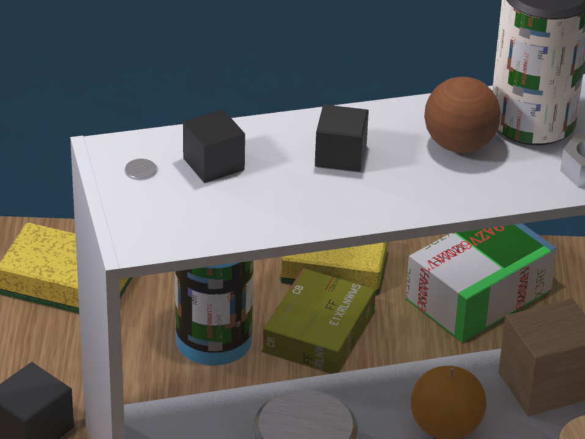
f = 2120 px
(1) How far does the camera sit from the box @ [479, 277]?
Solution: 1.86 m
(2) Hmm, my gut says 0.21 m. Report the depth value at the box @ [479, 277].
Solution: 1.86 m
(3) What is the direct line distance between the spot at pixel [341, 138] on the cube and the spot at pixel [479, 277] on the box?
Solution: 0.35 m
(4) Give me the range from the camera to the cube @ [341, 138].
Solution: 1.56 m
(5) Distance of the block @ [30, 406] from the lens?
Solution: 1.73 m
